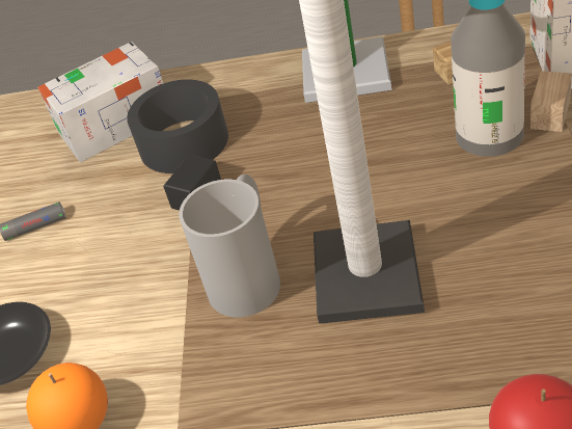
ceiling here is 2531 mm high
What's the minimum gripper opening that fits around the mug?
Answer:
Close to 64 mm.
